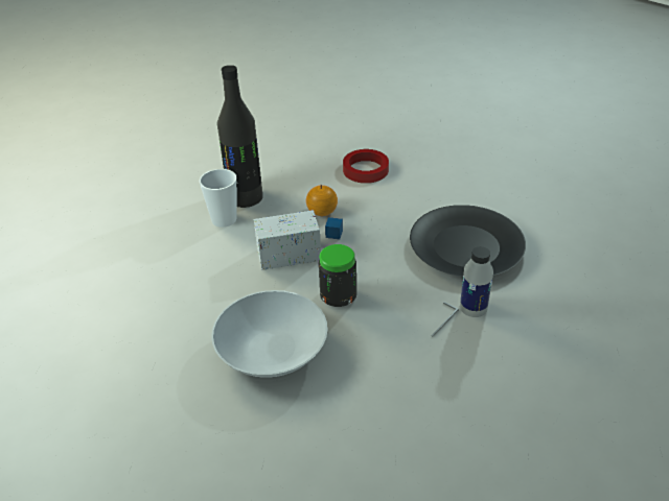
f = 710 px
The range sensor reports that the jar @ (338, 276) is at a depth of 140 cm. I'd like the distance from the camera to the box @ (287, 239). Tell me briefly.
Depth: 151.7 cm.
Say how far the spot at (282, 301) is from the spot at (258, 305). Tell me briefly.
I get 4.9 cm.
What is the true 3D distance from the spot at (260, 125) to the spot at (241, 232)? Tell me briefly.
I get 48.5 cm.
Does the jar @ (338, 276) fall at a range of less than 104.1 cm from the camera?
no
